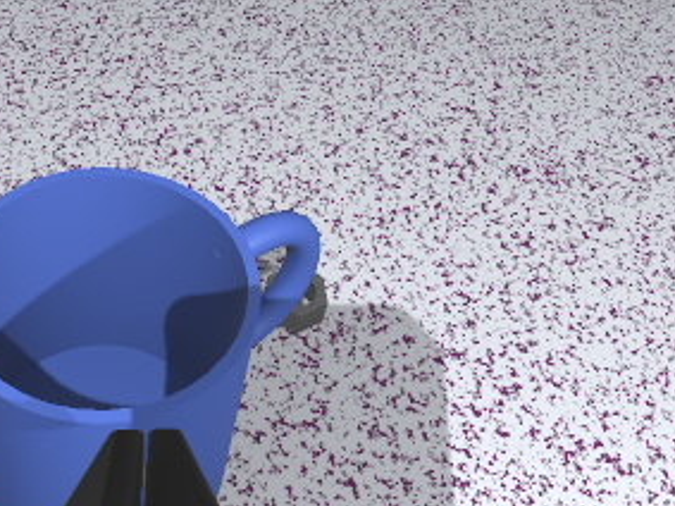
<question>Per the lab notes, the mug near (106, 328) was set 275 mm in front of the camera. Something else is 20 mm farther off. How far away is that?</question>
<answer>295 mm</answer>
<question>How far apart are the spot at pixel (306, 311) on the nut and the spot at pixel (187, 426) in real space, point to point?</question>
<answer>108 mm</answer>
